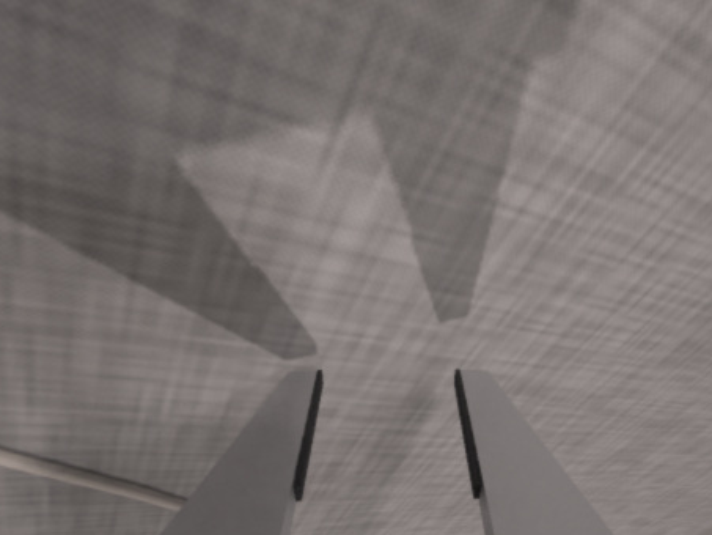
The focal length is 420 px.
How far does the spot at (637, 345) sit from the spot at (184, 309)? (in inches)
5.5

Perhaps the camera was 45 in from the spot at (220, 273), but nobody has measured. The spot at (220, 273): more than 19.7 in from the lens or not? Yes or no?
no

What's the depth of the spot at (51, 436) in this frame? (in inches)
4.9

